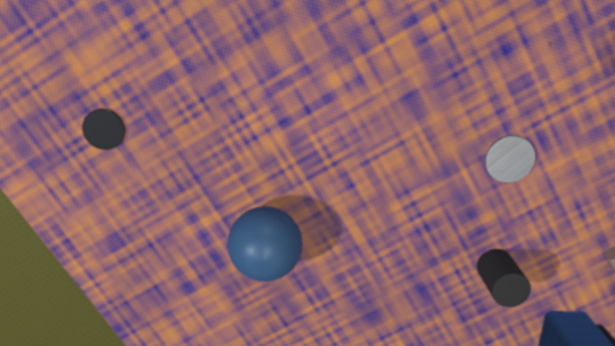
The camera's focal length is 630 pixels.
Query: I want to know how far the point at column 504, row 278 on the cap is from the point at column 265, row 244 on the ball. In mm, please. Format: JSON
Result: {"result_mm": 125}
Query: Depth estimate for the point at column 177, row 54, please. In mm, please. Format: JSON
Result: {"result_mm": 318}
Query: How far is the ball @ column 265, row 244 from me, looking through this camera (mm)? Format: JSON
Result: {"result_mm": 312}
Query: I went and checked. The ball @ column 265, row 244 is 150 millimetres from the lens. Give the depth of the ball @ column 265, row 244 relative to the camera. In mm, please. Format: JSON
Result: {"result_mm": 150}
